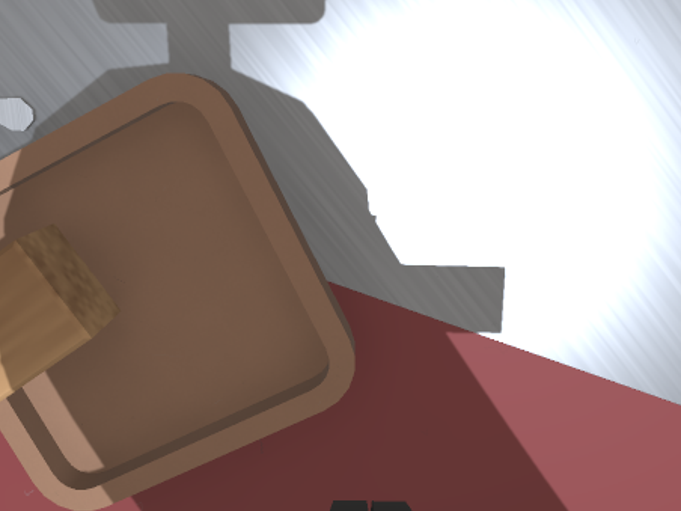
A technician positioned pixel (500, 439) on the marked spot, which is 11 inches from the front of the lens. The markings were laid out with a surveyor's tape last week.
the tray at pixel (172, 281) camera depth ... 10.4 inches
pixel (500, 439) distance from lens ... 11 inches
